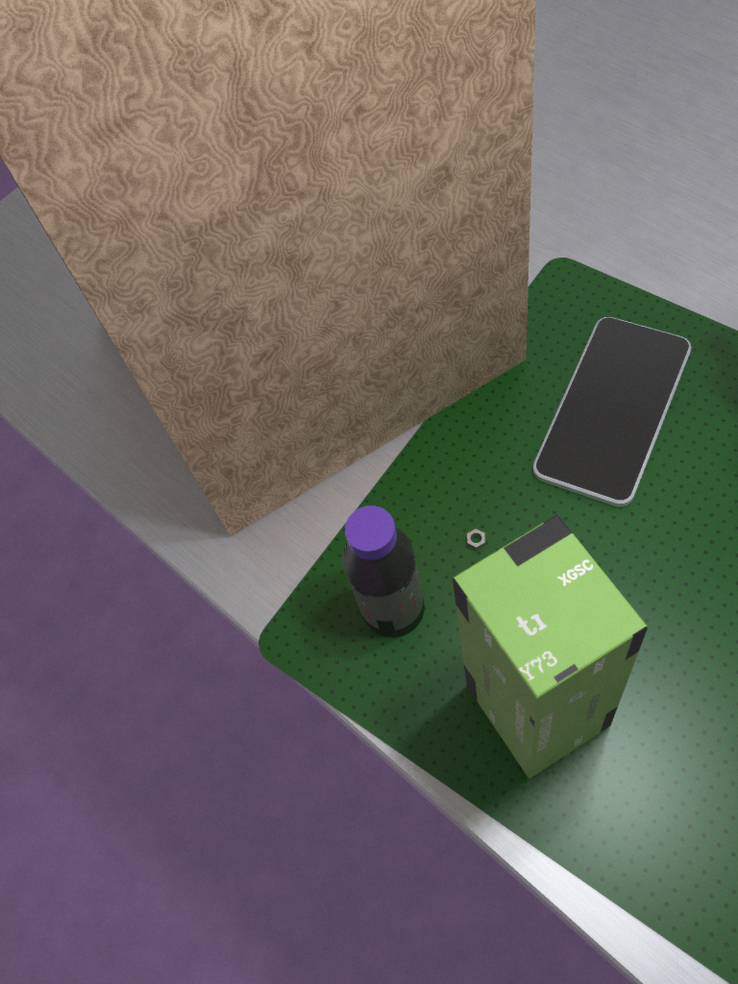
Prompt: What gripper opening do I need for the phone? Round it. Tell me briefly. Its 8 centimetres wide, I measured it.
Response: Measured across, the phone comes to 8 centimetres.

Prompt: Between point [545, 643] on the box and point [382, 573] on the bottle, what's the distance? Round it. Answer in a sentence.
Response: The direct distance between point [545, 643] on the box and point [382, 573] on the bottle works out to 16 centimetres.

